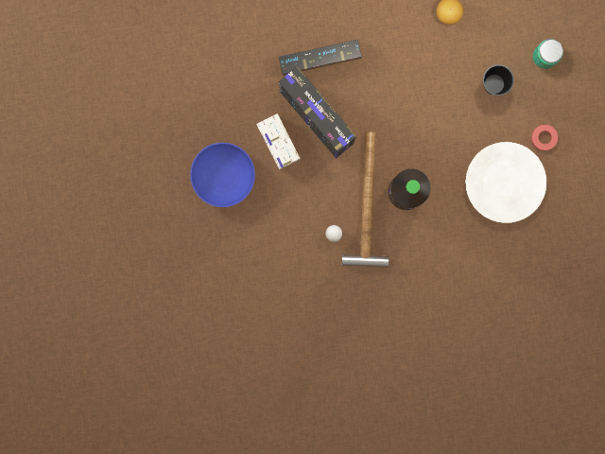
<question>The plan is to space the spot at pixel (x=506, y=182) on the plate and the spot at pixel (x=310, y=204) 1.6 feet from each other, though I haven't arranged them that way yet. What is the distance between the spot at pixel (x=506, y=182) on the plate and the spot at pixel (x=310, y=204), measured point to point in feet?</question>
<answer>1.5 feet.</answer>
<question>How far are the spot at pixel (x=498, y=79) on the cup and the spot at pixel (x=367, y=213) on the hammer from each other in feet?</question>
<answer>1.5 feet.</answer>
